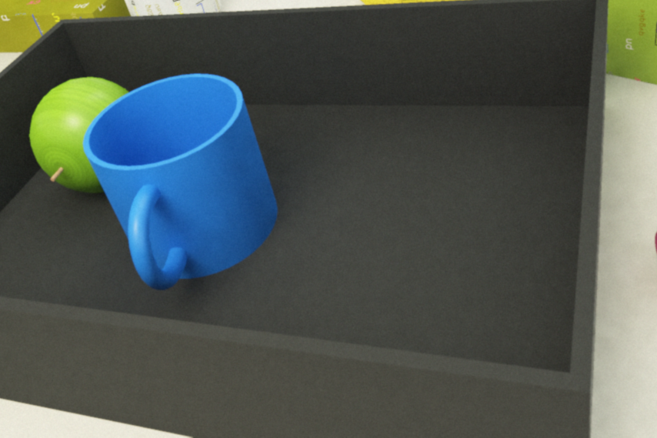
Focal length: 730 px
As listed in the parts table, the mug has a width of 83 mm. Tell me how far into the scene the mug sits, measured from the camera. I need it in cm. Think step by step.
Physical span: about 8.3 cm (your figure)
Endpoints: (113, 208), (258, 145)
Apparent span = sqrt((258 - 113)^2 + (208 - 145)^2) = 158 px
Depth = focal length * physical span / apparent span = 730 * 8.3 / 158 = 38.3 cm
